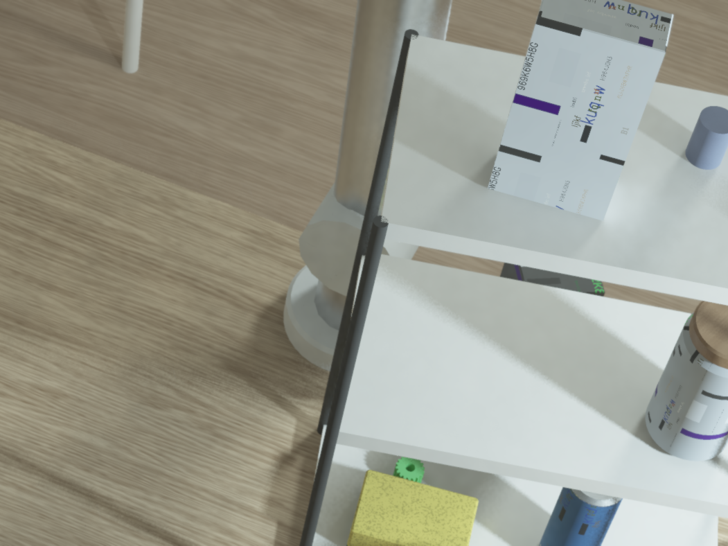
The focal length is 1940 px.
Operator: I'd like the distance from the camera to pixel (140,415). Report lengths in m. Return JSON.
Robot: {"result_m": 1.88}
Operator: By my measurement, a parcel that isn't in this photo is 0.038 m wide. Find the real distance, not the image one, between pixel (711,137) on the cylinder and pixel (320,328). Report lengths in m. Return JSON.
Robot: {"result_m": 0.62}
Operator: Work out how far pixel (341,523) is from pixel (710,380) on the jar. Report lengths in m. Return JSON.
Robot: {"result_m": 0.45}
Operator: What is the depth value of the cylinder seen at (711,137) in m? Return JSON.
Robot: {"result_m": 1.41}
